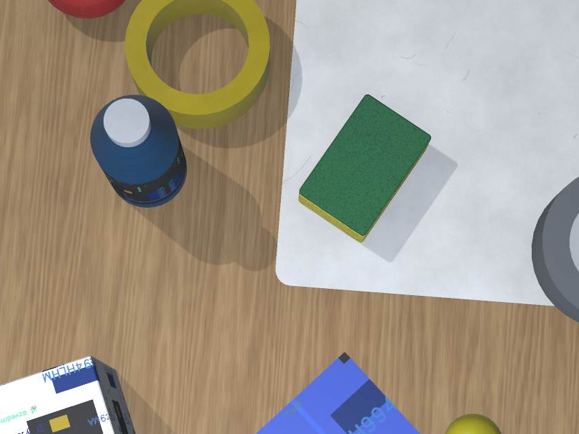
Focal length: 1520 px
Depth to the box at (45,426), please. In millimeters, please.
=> About 967 millimeters.
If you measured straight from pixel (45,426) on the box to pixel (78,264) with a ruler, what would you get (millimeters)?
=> I get 201 millimeters.
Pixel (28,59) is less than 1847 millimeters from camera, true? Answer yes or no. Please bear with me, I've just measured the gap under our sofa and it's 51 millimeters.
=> Yes.
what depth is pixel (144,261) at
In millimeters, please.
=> Somewhere near 1144 millimeters.
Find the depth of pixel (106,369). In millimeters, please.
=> Its depth is about 1059 millimeters.
